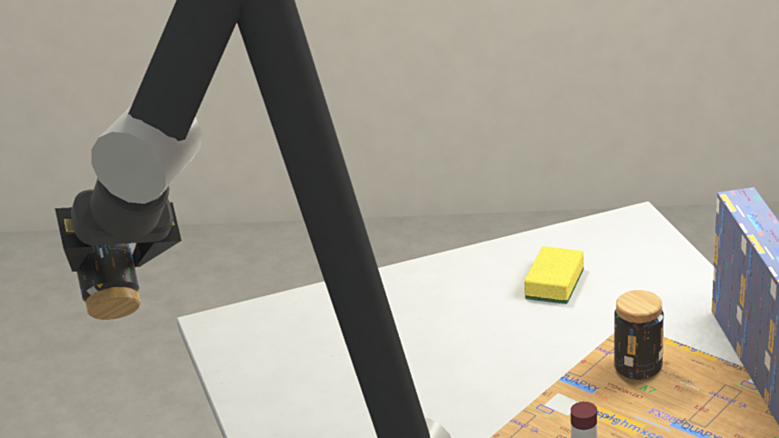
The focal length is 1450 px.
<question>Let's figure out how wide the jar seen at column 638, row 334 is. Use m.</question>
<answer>0.07</answer>
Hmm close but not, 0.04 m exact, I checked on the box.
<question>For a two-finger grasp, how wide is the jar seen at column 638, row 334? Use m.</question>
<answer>0.04</answer>
